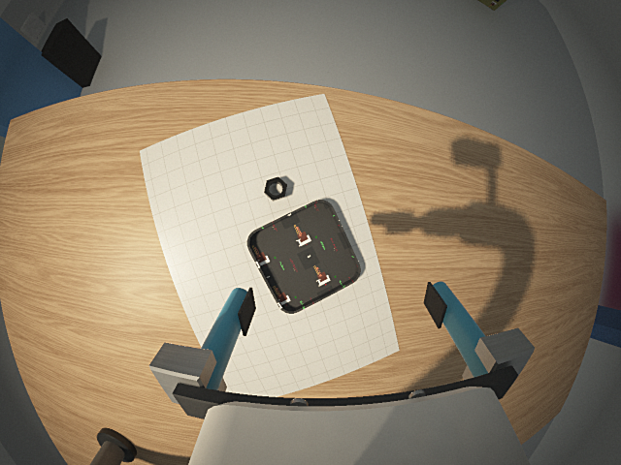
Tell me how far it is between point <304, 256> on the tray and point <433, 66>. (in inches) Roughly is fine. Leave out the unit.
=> 63
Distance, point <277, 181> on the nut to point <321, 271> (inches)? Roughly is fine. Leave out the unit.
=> 5
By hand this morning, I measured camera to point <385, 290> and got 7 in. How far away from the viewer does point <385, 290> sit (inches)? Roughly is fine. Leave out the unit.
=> 7
